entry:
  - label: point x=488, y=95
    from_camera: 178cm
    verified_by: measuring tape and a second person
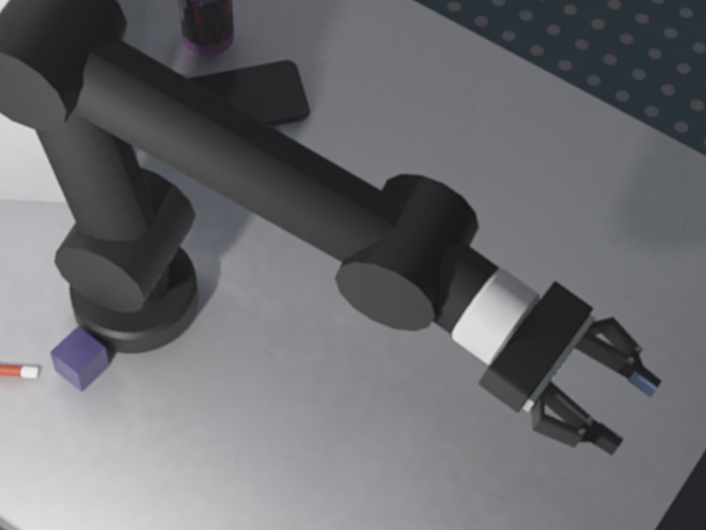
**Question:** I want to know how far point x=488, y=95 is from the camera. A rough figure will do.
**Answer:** 178cm

